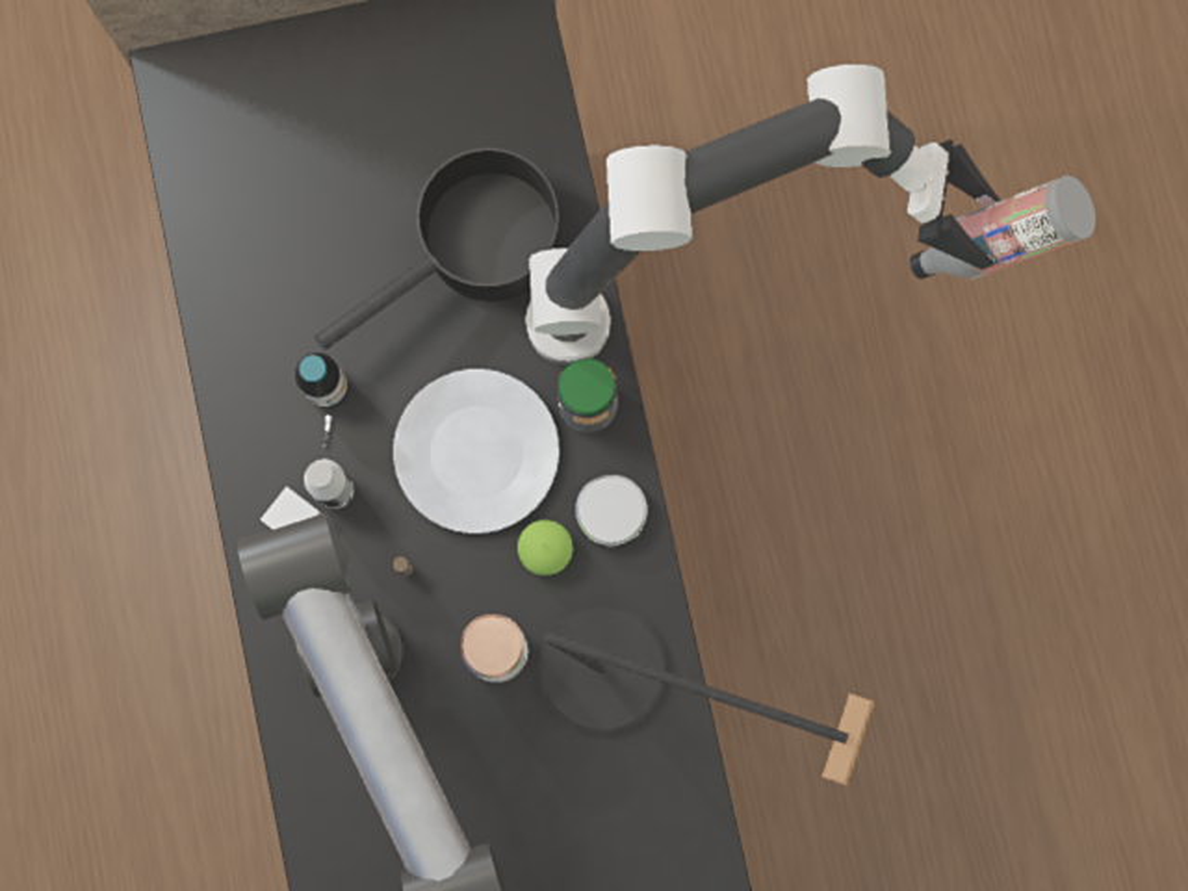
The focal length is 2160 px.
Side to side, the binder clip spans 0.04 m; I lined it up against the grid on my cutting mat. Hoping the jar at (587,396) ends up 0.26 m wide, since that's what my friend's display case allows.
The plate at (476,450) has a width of 0.2 m.
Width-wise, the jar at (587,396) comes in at 0.07 m.
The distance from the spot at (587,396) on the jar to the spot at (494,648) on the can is 0.31 m.
